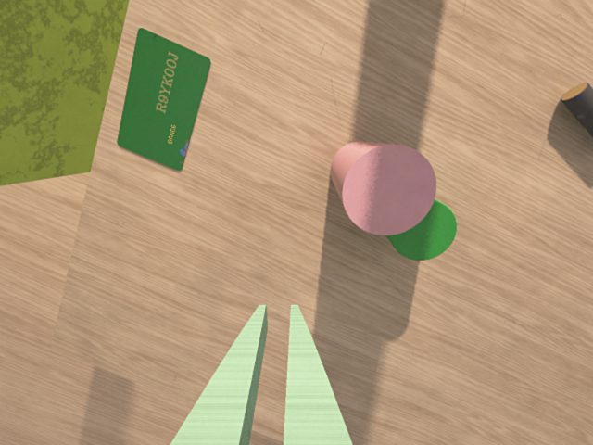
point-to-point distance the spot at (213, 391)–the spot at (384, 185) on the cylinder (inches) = 4
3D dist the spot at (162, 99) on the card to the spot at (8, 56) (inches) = 16.8
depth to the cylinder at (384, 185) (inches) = 4.8
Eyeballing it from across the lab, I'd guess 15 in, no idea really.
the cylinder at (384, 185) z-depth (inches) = 4.8
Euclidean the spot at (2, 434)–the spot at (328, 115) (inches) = 85.8
